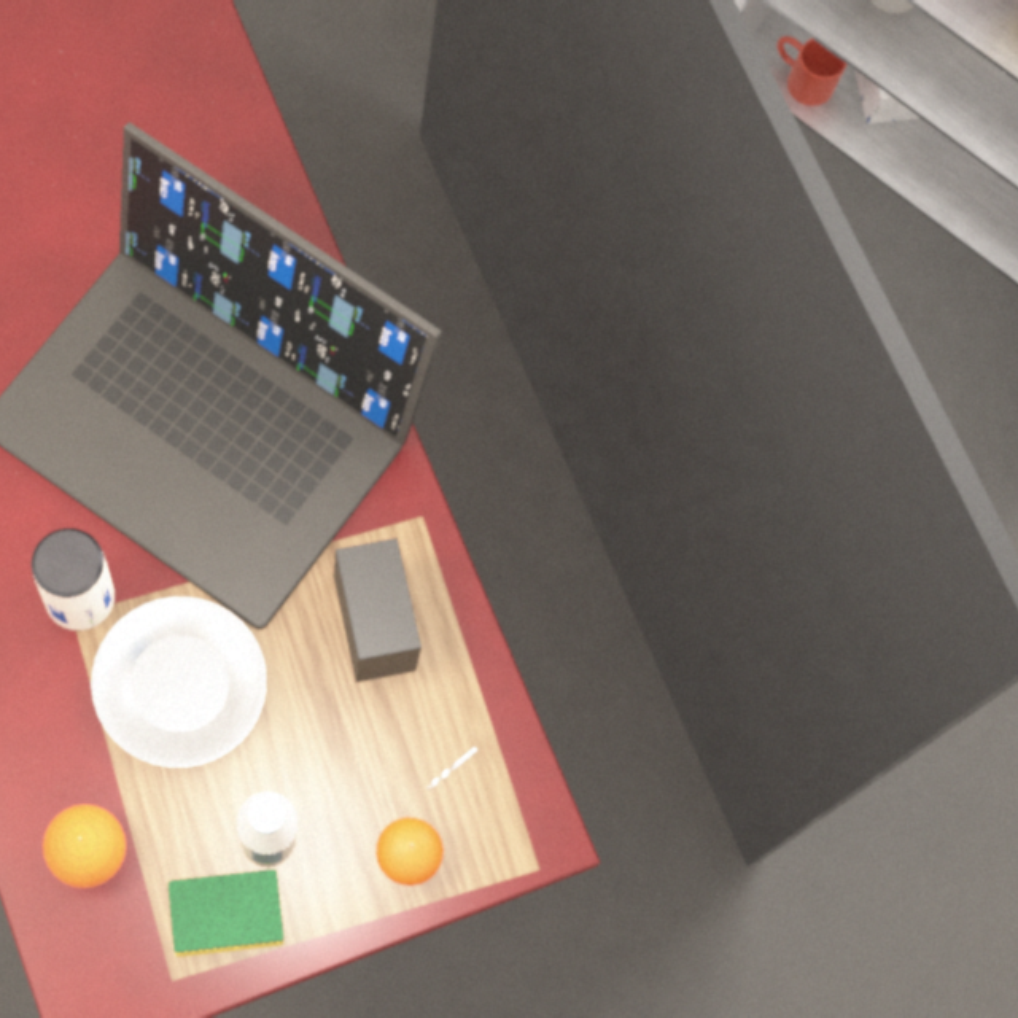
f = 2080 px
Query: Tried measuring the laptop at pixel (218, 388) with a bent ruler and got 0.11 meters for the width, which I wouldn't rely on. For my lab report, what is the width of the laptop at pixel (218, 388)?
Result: Approximately 0.35 meters
